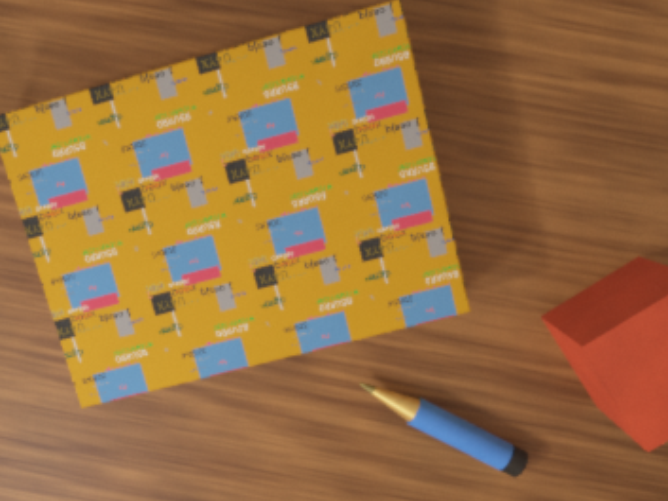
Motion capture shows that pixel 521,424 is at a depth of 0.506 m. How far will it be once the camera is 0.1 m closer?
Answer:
0.406 m
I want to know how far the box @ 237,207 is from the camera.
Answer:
0.44 m
